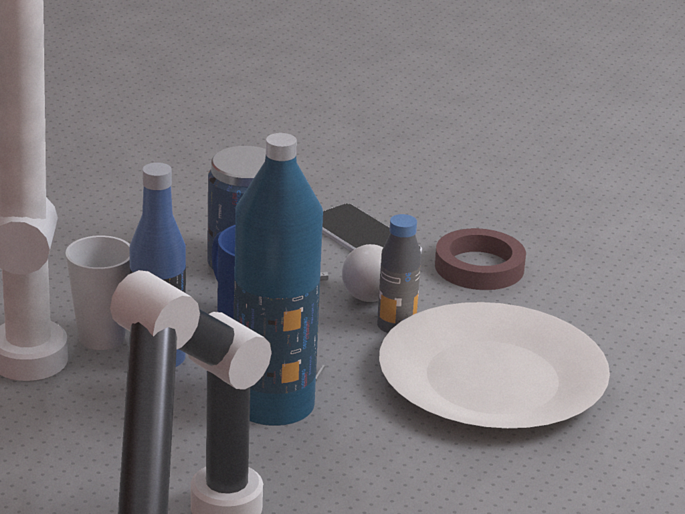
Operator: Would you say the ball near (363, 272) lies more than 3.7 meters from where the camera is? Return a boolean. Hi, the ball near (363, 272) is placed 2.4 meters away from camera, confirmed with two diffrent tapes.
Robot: false
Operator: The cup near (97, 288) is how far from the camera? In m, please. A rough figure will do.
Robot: 2.3 meters
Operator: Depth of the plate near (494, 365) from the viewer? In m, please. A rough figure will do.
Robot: 2.3 meters
